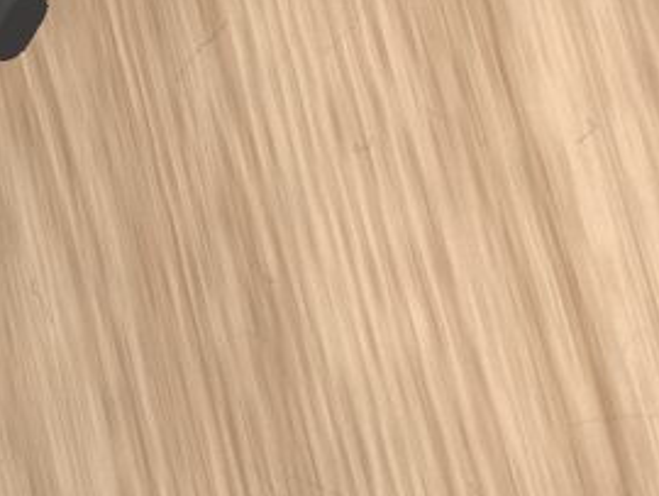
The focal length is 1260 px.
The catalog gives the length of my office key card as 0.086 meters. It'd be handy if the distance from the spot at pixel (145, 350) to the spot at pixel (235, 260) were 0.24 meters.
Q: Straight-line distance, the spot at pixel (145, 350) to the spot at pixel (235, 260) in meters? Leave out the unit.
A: 0.021
